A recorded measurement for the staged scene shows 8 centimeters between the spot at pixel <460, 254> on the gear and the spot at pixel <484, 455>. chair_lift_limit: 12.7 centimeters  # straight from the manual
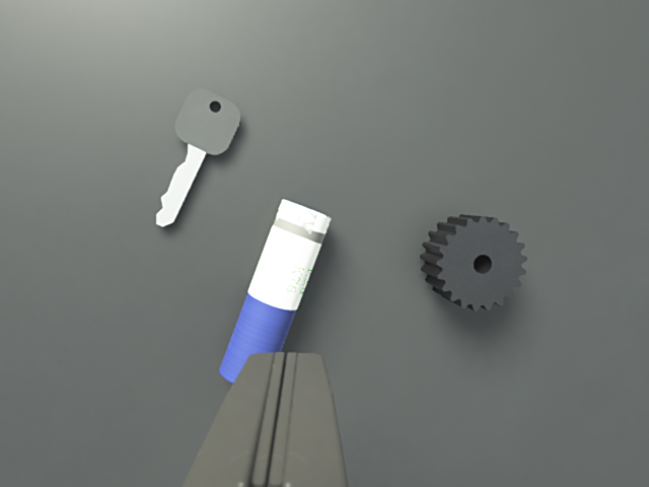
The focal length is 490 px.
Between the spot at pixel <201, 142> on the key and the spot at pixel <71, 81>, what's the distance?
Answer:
4.2 centimeters.
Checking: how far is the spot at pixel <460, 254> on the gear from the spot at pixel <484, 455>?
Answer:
8 centimeters.
